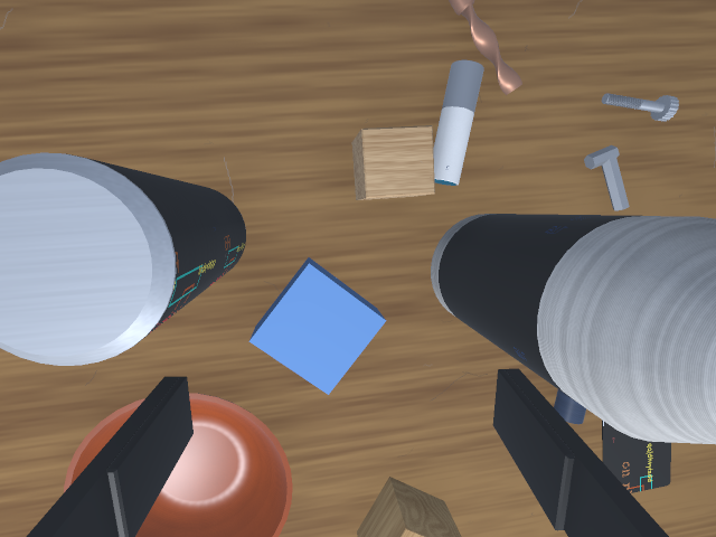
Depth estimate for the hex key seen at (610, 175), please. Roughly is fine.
0.25m or so.

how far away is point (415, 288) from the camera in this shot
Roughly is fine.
About 0.25m.

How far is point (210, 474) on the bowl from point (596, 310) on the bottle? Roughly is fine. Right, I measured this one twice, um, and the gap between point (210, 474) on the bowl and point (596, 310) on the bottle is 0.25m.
Using the given value, 0.25m.

